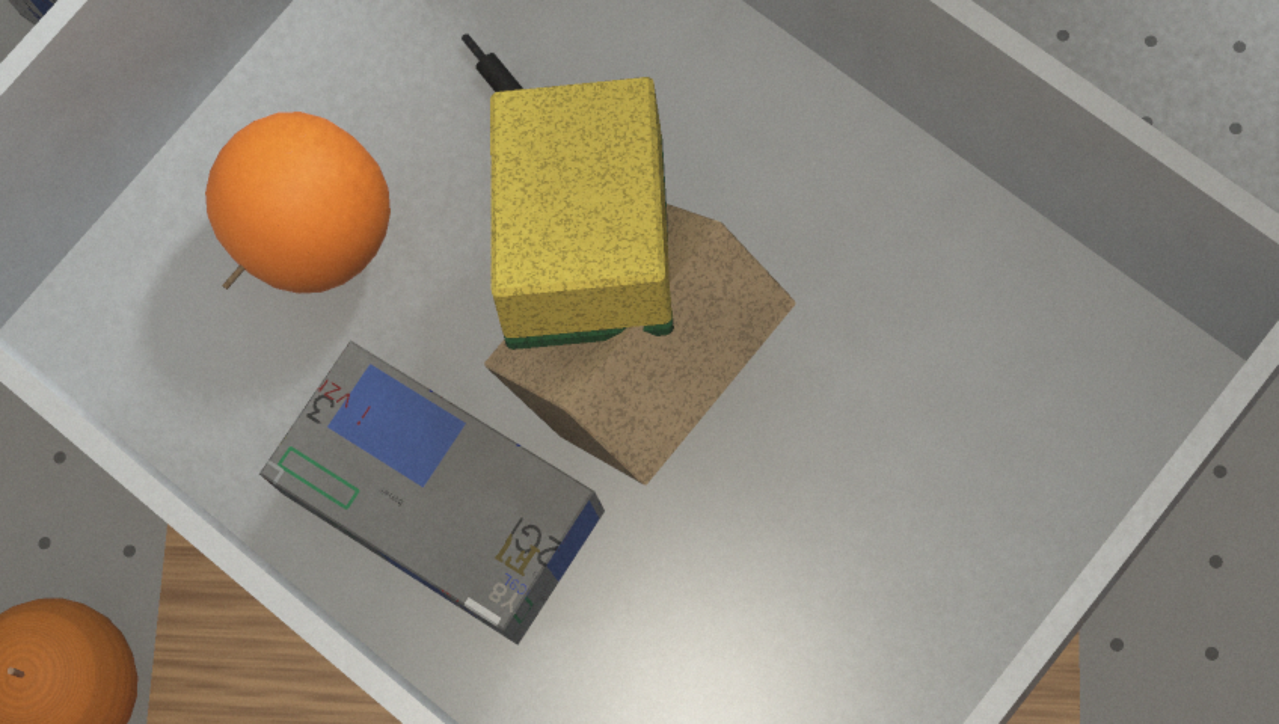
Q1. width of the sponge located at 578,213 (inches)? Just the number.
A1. 2.3

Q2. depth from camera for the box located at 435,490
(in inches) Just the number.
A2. 31.9

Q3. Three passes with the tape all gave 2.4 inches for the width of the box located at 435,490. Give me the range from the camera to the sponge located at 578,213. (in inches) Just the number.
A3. 30.8

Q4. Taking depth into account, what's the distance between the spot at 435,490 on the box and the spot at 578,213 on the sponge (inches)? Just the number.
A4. 4.7

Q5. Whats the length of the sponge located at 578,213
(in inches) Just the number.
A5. 3.8

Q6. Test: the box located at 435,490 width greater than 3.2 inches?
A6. no

